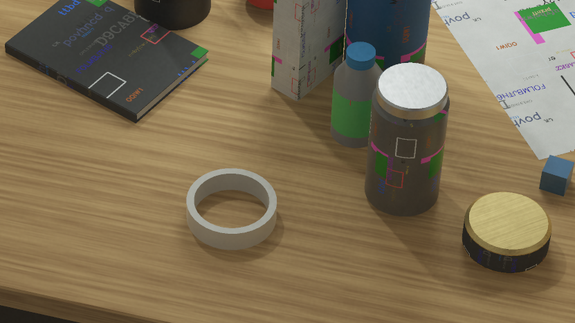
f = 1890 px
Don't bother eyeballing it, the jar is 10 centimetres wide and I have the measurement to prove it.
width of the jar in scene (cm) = 10
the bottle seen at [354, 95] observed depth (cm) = 265
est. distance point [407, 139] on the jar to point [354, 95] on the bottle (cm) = 16
